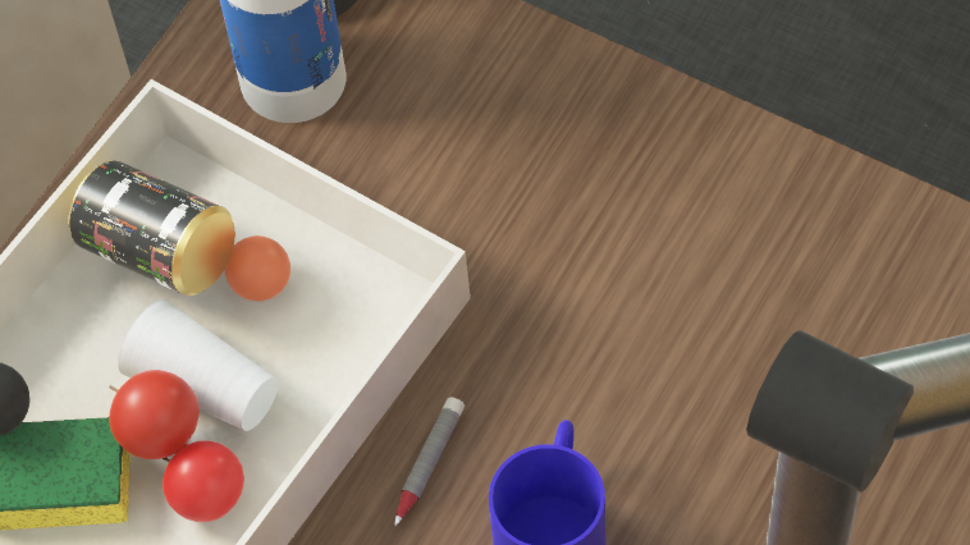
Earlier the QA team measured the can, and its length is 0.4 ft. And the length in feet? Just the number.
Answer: 0.4
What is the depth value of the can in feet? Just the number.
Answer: 6.2
